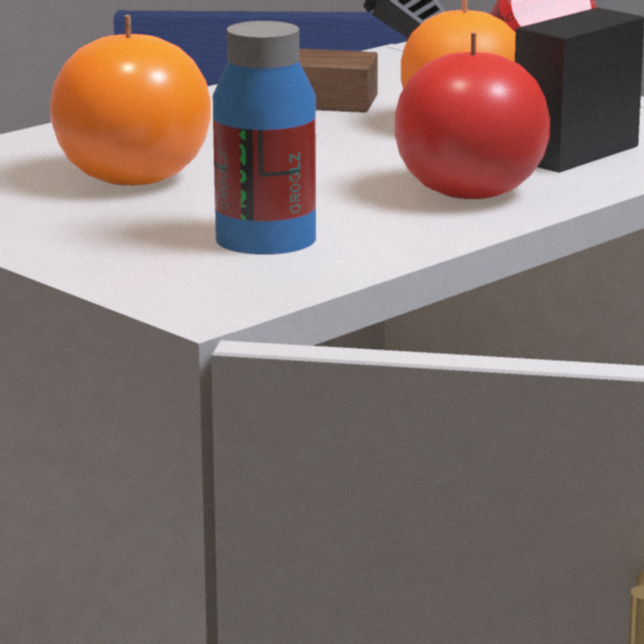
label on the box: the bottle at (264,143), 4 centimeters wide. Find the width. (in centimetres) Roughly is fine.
4
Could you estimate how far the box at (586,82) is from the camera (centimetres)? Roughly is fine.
97
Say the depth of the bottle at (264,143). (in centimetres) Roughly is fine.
84
